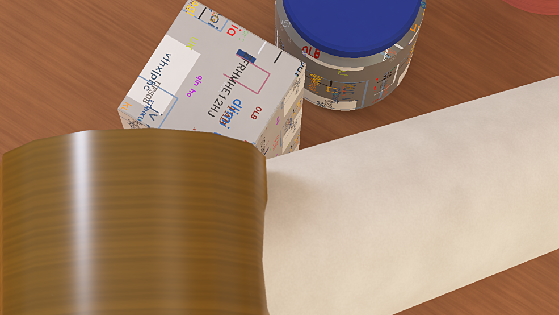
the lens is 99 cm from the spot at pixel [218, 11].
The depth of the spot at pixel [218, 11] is 99 cm.
